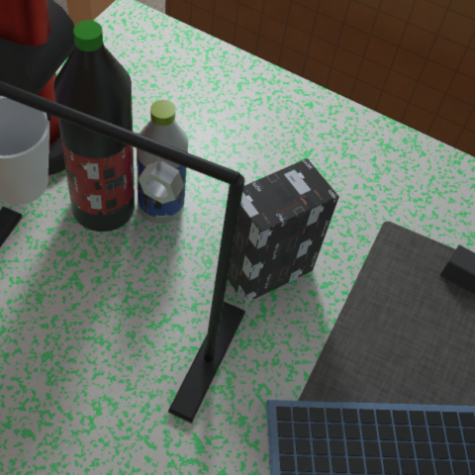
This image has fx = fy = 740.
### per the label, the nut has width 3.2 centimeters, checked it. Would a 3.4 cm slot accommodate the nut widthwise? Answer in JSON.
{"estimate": true}

